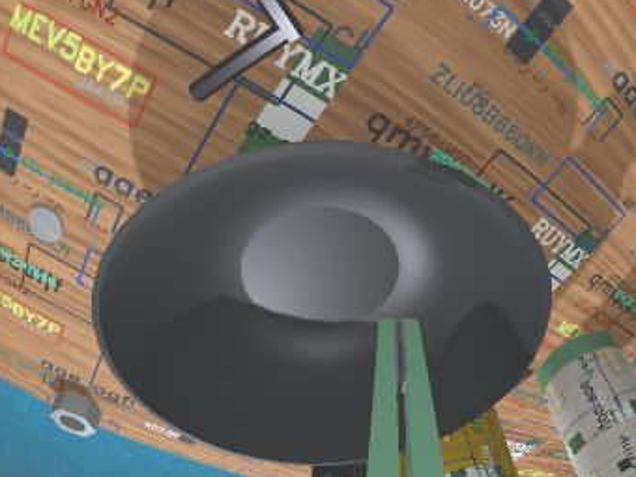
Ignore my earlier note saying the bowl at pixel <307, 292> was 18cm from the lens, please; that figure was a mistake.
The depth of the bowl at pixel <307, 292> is 21.1cm.
